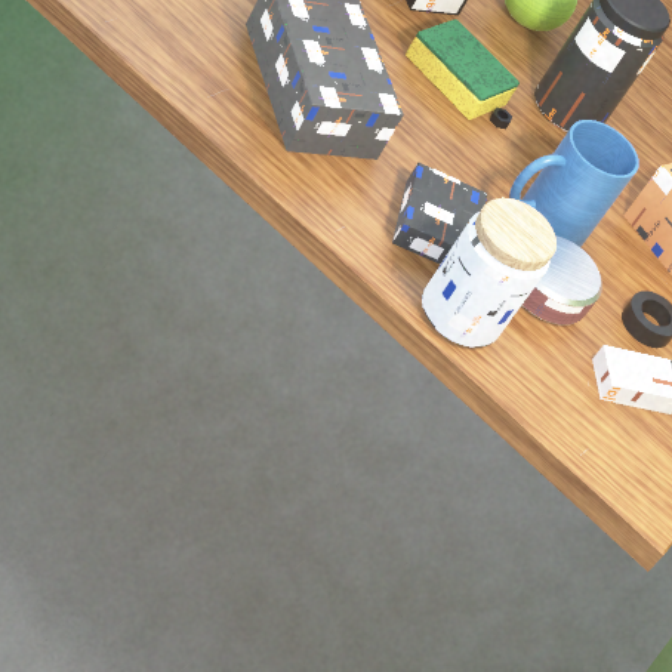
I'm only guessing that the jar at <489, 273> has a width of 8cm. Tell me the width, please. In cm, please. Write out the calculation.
Depth ≈ 141.1 cm
Edge pixels: (451, 247), (525, 296)
Size in pixels = √((525 − 451)² + (296 − 247)²) = 89 px
Focal length ≈ 1690 px
Physical size = depth × size in pixels ÷ focal length = 141.1 × 89 ÷ 1690 = 7.4 cm
